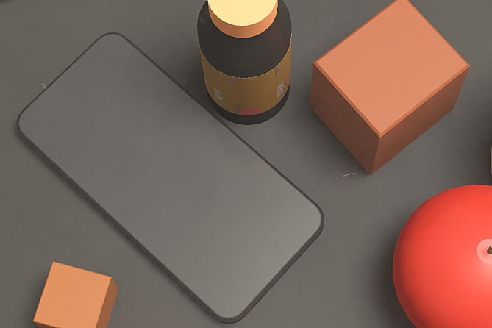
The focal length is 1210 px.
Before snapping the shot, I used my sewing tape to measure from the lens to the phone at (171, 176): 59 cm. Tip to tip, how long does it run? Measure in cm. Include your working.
Distance from the camera ≈ 59.0 cm (your figure)
Endpoints: (61, 72), (281, 276)
Apparent size = sqrt((281 - 61)^2 + (276 - 72)^2) = 300 px
Actual size = distance from the camera * apparent size / focal length = 59.0 * 300 / 1210 = 14.6 cm
